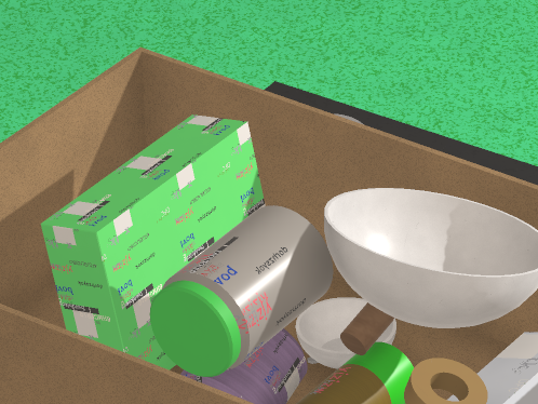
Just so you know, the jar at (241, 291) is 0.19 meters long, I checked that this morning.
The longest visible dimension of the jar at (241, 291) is 0.19 meters.
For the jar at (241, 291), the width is 0.1 meters.
